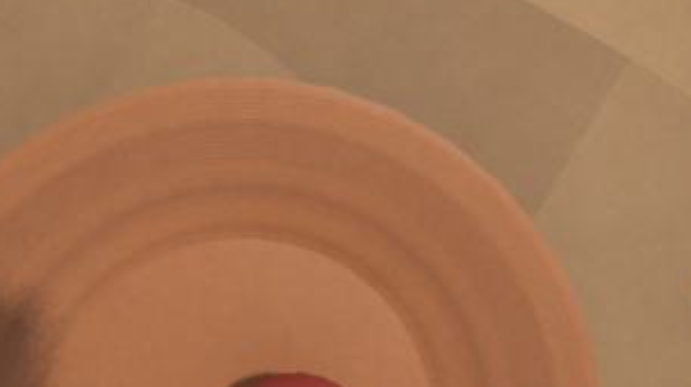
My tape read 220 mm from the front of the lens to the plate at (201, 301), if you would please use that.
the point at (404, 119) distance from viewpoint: 214 mm
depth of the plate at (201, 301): 220 mm
